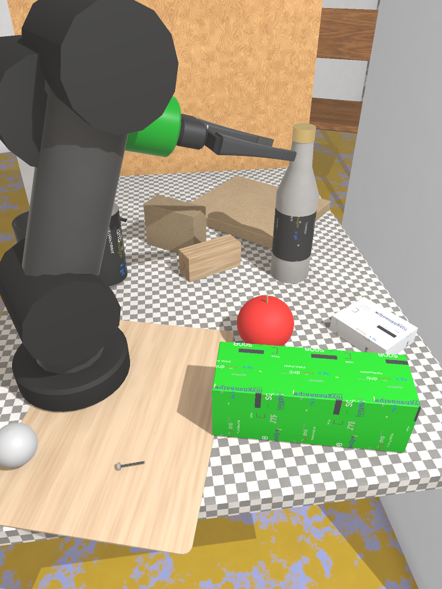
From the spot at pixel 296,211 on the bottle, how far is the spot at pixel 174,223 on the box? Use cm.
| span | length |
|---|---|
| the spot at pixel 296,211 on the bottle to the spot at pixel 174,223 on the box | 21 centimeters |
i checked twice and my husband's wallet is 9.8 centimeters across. 21
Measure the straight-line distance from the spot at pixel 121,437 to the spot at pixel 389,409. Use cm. 27
